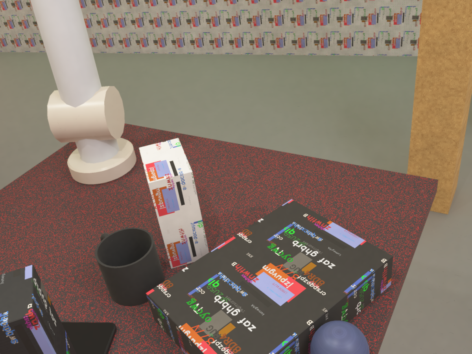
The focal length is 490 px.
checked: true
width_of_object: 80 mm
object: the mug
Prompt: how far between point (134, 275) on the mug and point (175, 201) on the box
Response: 115 mm

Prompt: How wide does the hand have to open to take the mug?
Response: 80 mm

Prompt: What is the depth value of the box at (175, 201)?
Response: 700 mm

